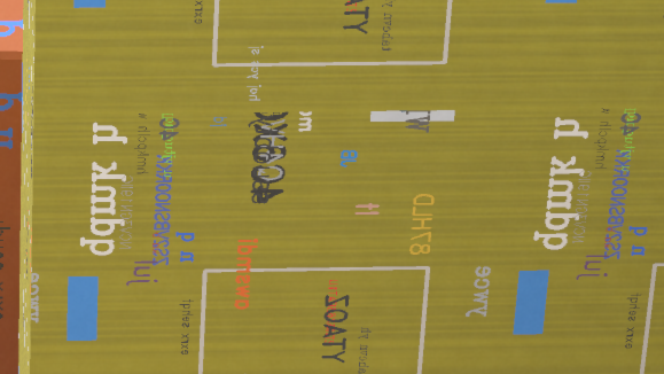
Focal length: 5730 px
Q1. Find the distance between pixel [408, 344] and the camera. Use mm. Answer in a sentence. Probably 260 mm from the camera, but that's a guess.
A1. Its depth is about 702 mm.

